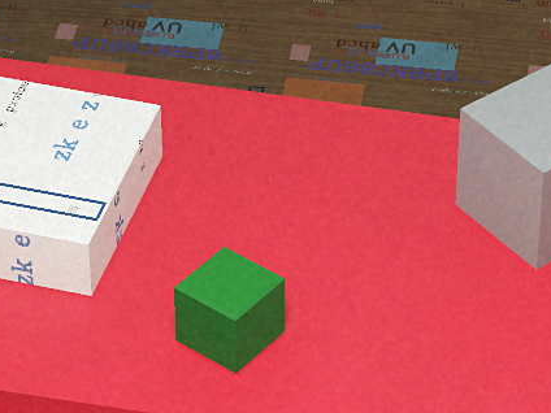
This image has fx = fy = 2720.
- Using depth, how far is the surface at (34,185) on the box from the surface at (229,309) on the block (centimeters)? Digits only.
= 10.2
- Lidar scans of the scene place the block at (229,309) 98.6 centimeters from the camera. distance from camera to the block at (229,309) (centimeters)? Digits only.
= 98.6
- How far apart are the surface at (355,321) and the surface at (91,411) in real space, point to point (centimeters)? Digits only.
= 10.6
